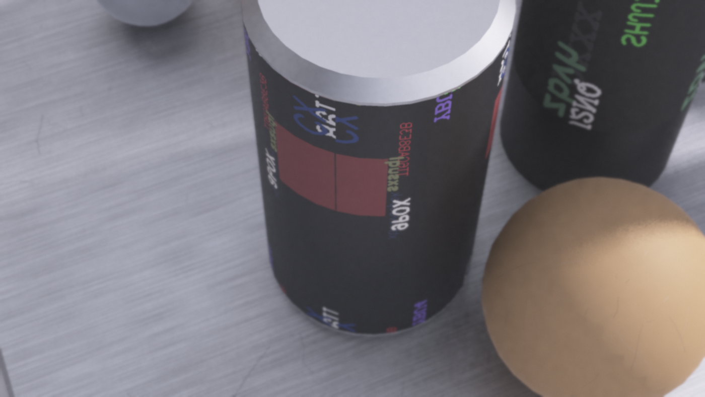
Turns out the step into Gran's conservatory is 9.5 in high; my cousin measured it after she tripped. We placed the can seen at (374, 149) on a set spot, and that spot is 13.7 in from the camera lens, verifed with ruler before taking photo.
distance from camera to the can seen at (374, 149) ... 13.7 in
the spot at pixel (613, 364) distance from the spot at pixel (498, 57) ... 4.5 in
